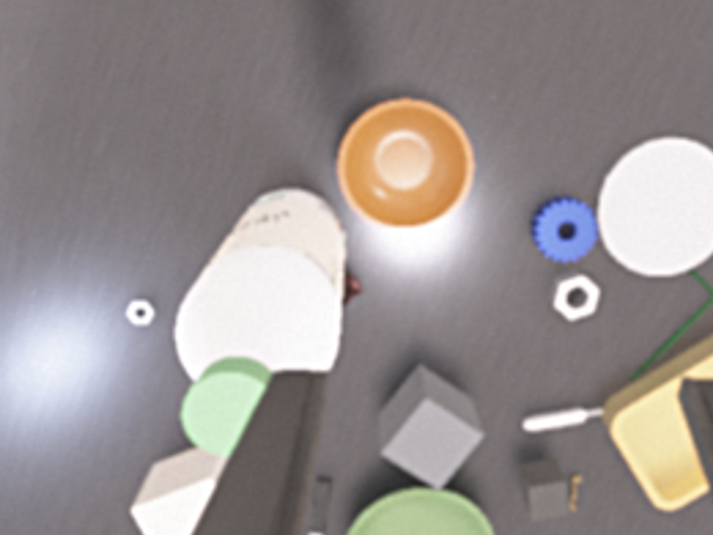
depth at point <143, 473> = 476 mm.
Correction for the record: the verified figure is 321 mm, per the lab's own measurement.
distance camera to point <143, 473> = 321 mm.
